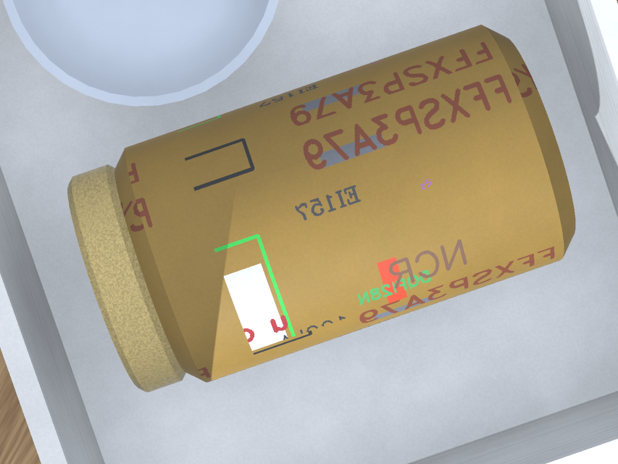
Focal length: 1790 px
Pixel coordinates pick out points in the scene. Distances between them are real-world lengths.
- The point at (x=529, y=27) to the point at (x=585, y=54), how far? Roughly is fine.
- 4 centimetres or so.
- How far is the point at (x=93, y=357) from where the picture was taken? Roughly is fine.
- About 59 centimetres from the camera.
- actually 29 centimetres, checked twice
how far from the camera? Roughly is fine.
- The depth is 29 centimetres.
